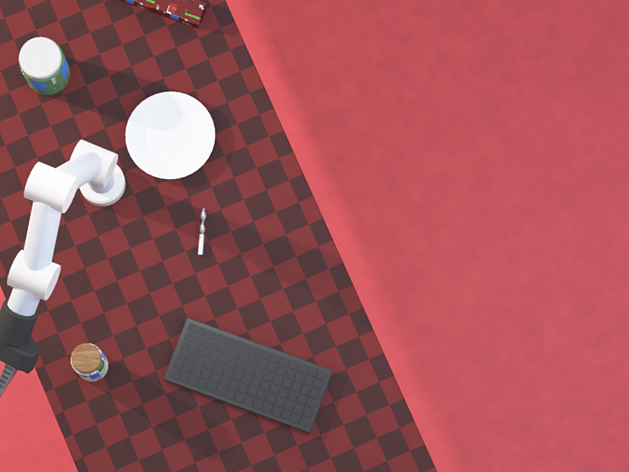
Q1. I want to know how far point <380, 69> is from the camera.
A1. Seen from the camera, point <380, 69> lies at a depth of 4.88 m.

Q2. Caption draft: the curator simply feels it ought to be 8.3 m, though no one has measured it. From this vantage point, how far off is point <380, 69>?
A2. Point <380, 69> sits 4.88 m from the camera.

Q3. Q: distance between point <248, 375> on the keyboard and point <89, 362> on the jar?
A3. As the crow flies, point <248, 375> on the keyboard to point <89, 362> on the jar is 0.32 m.

